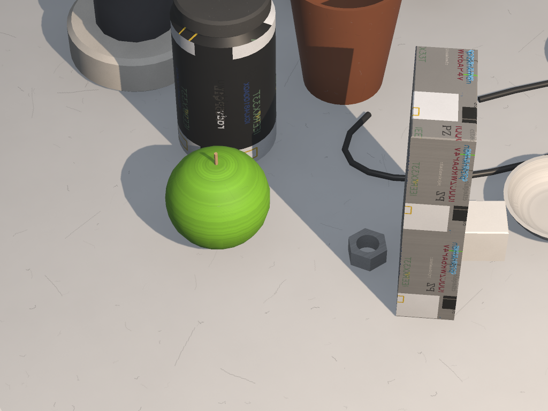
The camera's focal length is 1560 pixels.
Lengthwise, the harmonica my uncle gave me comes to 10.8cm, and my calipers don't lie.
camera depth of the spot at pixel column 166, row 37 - 122.6cm
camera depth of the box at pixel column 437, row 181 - 97.7cm
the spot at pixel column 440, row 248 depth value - 102.3cm
